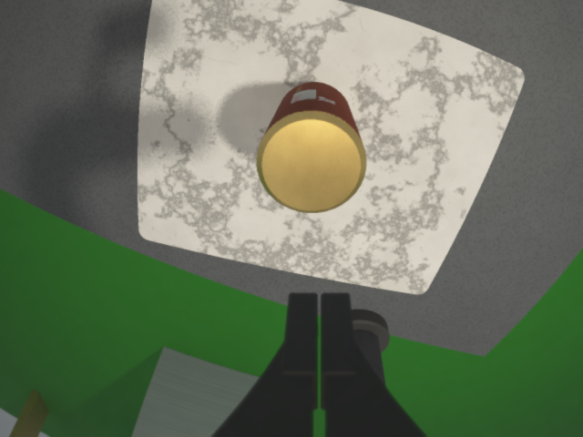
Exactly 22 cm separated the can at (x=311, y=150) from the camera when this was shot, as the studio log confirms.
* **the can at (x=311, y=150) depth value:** 22 cm.
